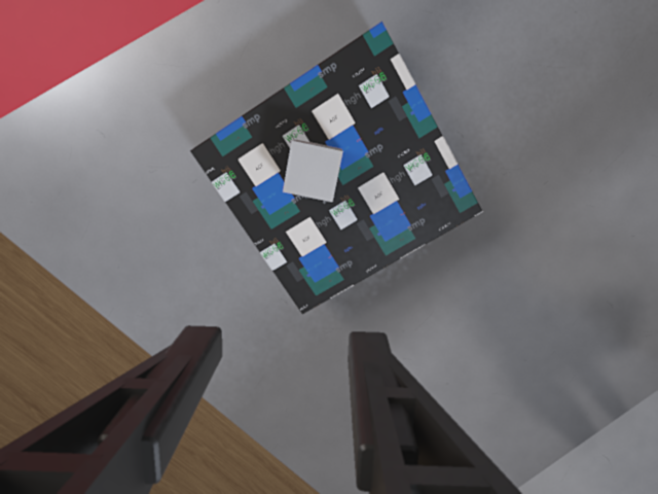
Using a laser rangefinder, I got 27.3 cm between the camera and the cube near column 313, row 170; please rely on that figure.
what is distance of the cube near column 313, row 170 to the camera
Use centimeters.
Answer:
27.3
